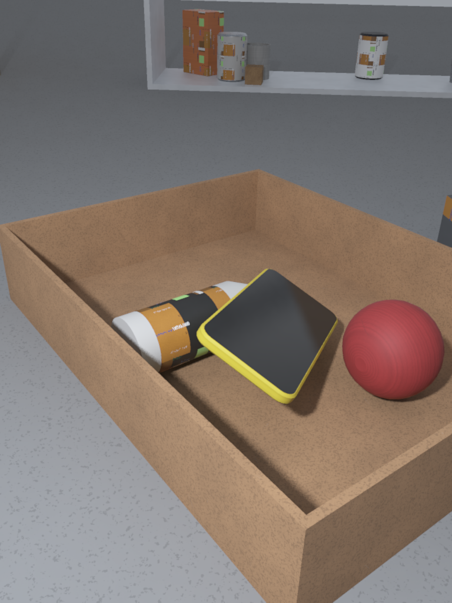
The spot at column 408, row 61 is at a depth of 196.6 centimetres.
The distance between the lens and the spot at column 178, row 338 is 44.5 centimetres.
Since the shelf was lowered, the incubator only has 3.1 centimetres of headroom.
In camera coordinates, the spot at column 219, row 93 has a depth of 143.9 centimetres.
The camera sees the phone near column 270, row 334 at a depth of 42 centimetres.
